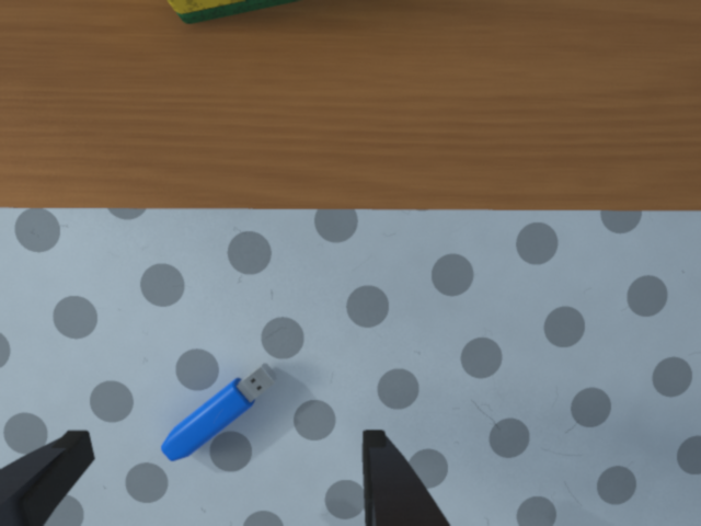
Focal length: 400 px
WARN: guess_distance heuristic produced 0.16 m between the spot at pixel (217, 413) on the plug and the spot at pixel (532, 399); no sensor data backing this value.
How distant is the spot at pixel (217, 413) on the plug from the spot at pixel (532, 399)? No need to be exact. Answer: 0.12 m.
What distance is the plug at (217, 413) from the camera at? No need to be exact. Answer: 0.15 m.
